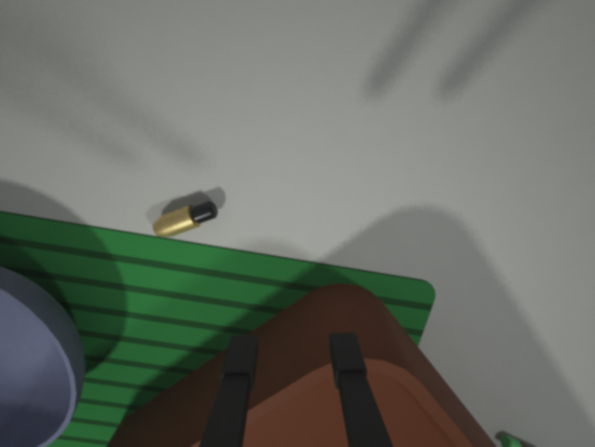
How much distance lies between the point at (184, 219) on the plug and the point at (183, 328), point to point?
3.6in.
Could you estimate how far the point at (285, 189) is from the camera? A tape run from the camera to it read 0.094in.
It looks closer to 7.7in, so I'd double-check that 0.094in.
